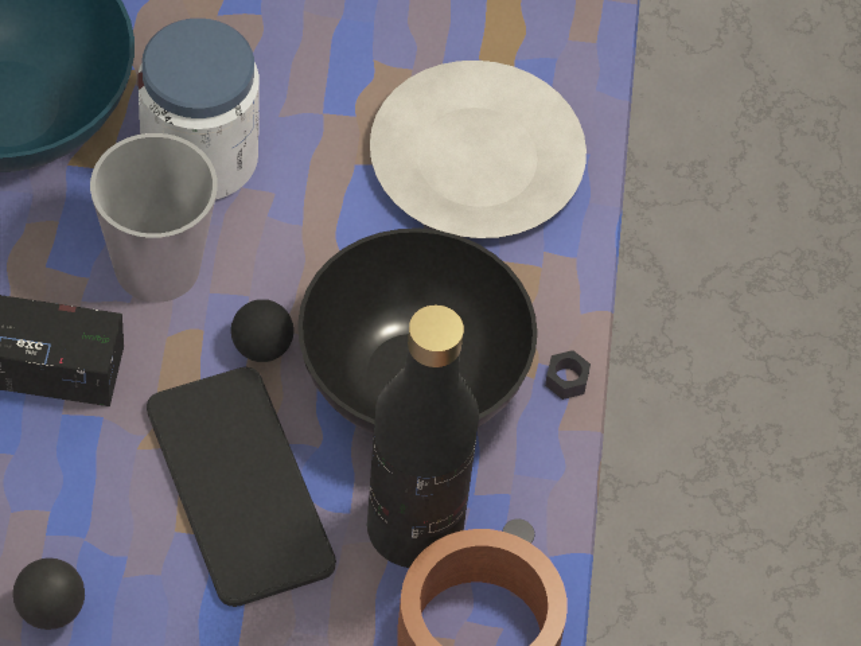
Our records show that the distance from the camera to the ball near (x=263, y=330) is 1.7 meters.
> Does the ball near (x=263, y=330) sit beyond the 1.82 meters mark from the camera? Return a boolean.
false
